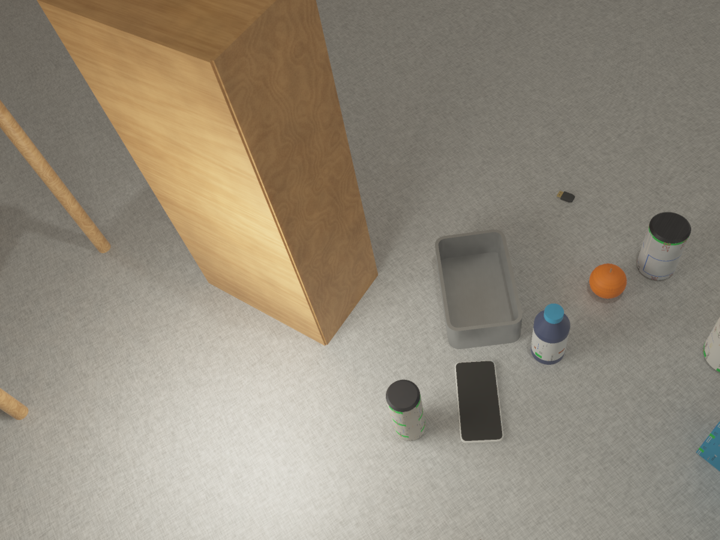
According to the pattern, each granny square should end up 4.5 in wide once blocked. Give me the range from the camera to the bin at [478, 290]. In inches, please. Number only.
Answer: 50.3
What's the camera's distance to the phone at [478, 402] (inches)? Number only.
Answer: 45.3
